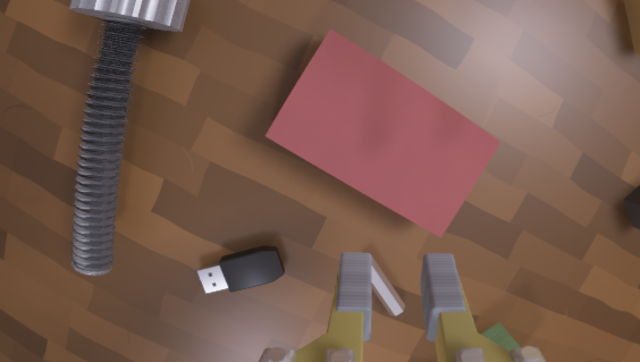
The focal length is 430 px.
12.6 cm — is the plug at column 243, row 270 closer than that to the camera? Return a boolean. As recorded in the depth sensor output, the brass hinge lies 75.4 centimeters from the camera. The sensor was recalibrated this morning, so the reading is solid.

false

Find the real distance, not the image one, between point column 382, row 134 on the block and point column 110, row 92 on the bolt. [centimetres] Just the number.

10.7

